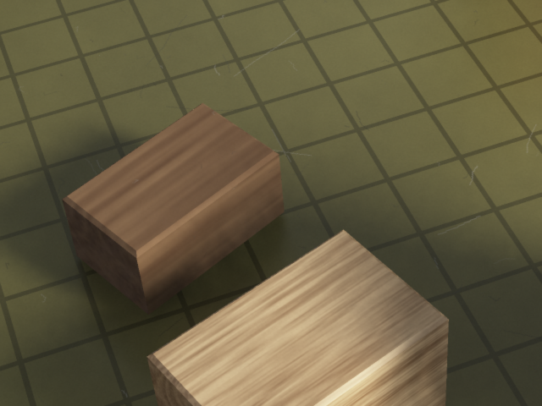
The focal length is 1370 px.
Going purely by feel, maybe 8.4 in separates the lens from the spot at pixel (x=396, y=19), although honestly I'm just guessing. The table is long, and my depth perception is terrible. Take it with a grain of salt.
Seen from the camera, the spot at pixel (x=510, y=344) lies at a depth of 16.1 in.
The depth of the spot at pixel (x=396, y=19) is 20.3 in.
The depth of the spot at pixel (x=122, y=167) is 16.9 in.
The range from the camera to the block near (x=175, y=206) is 16.4 in.
